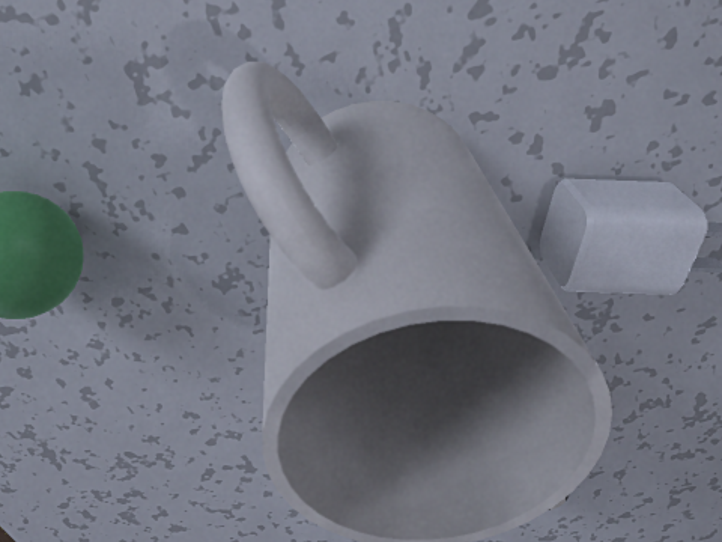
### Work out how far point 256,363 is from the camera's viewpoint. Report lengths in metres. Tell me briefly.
That's 0.25 metres.

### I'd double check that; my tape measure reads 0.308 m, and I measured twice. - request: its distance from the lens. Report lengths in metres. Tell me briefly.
The answer is 0.308 metres.

